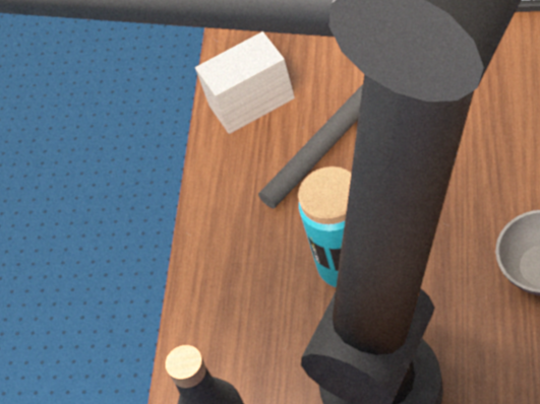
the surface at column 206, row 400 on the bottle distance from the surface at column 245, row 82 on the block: 460 mm
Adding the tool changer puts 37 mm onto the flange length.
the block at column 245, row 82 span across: 99 mm
